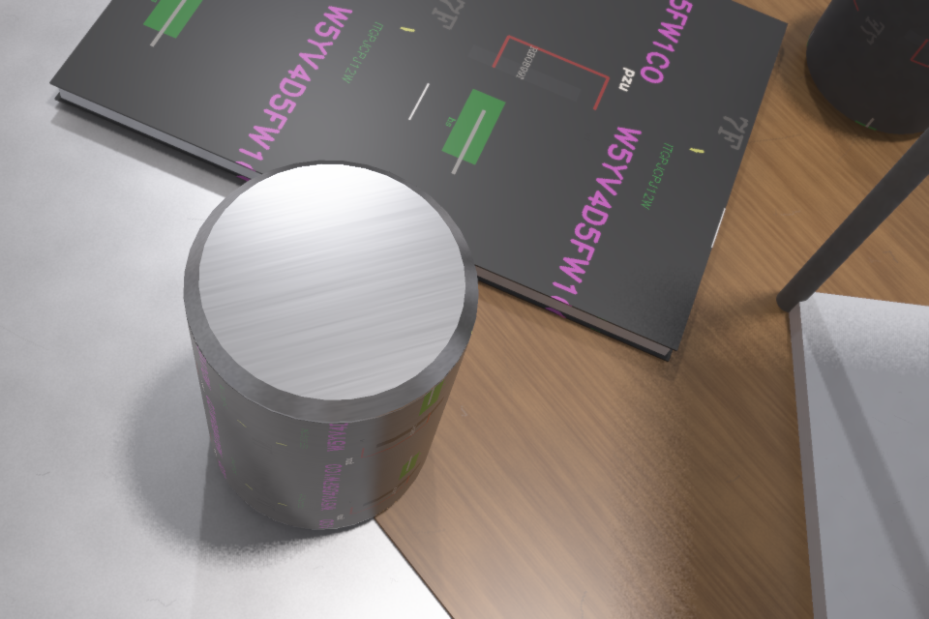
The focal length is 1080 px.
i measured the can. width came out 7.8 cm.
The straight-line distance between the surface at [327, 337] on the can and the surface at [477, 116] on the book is 19.7 cm.
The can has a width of 7.8 cm.
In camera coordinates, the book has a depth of 45.7 cm.
